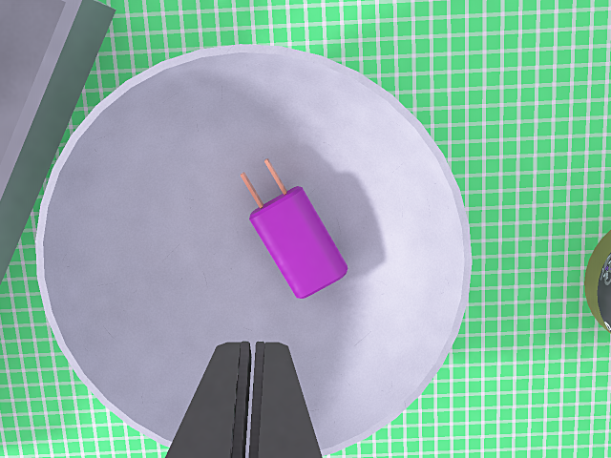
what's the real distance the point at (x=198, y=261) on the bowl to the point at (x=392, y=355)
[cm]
10.4 cm

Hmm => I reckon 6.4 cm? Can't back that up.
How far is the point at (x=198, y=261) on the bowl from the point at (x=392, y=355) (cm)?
10.4 cm

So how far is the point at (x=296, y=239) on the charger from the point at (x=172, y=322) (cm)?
7.5 cm

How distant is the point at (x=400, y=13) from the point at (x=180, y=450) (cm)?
23.7 cm

